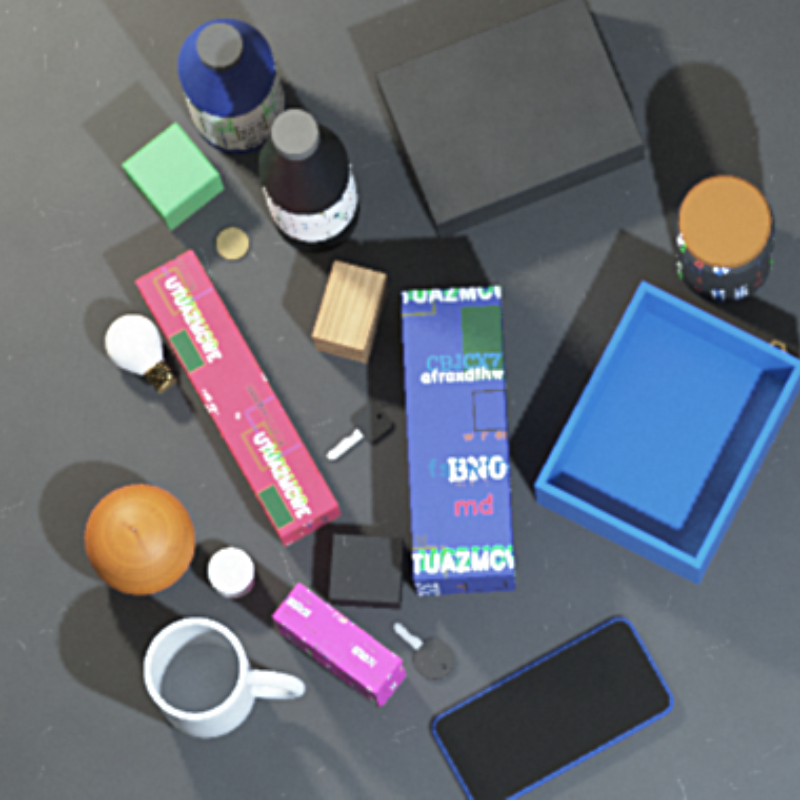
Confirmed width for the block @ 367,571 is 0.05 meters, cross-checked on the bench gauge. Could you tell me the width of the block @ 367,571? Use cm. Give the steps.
Physical size = 5.0 cm (your figure)
No estimate is needed, so the answer is 5.0 cm.
